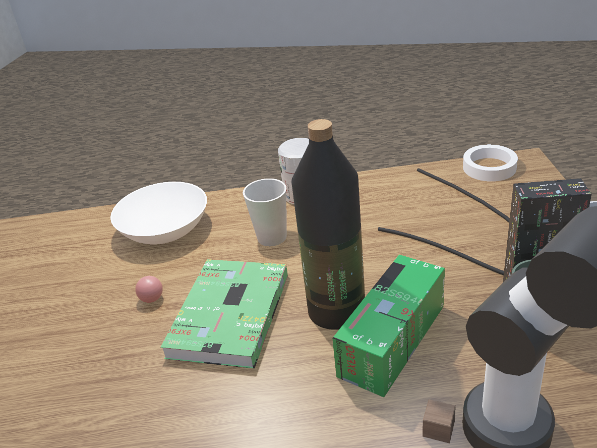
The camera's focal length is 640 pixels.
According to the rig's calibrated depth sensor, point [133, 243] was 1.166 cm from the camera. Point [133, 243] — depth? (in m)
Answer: That 1.166 cm doesn't fit this picture. I'd estimate 1.166 m.
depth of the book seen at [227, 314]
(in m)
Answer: About 0.949 m from the camera.
